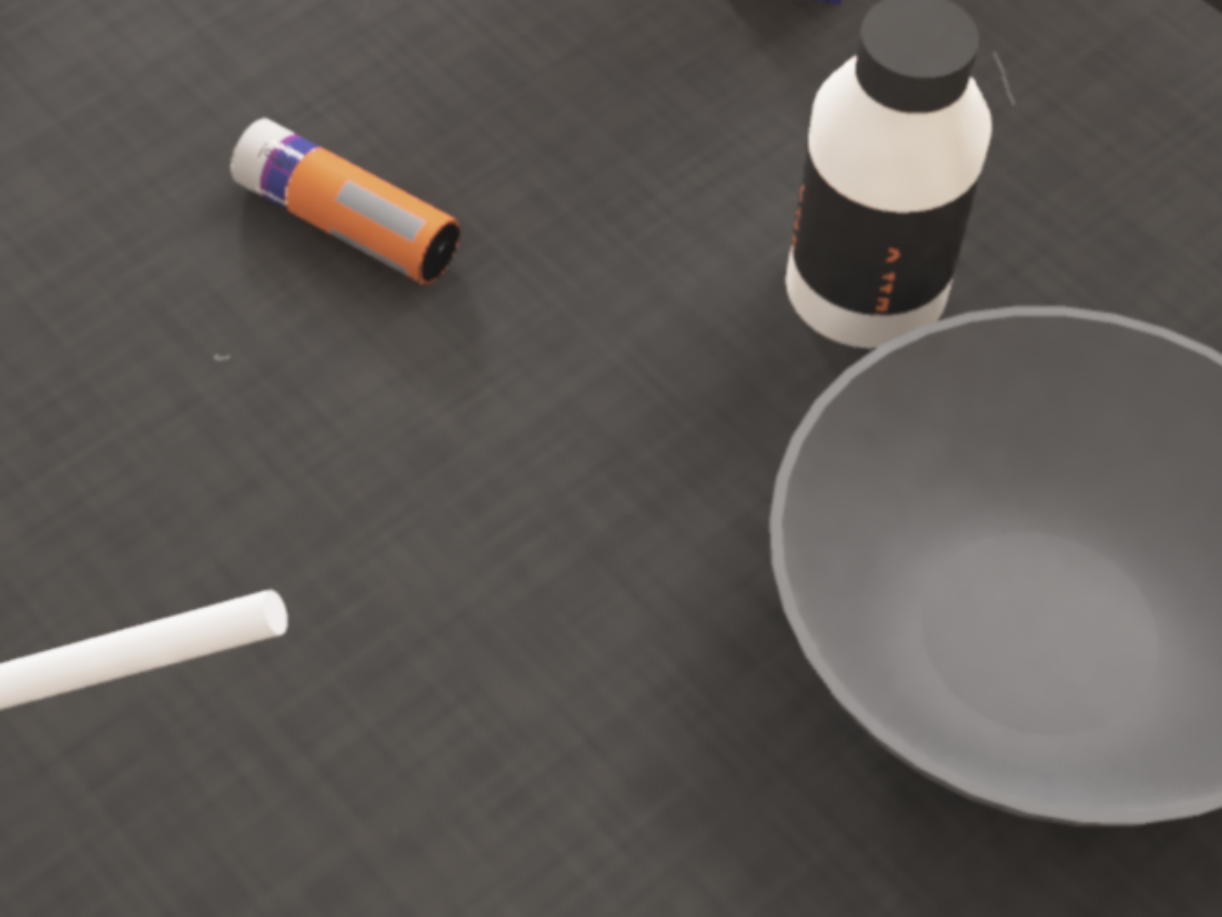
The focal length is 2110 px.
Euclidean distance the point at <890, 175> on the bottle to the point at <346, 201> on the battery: 16.1 cm
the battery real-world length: 7.4 cm
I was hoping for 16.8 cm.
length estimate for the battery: 7.4 cm
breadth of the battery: 2.1 cm
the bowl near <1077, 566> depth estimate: 57 cm
